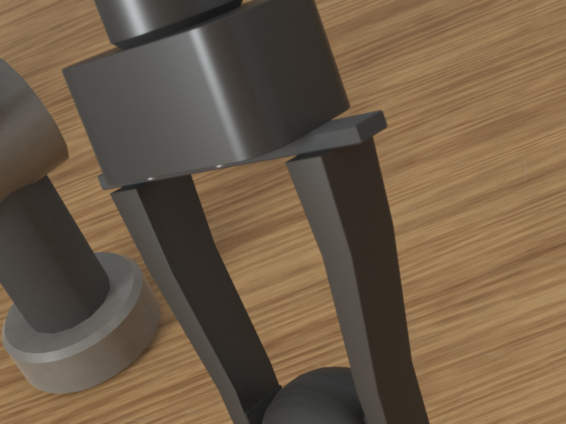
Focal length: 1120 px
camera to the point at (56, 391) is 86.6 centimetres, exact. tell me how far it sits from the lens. 86.6 centimetres
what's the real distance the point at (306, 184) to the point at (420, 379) 33.5 centimetres
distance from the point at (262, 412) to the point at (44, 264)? 32.3 centimetres
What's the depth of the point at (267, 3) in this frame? 44.6 centimetres
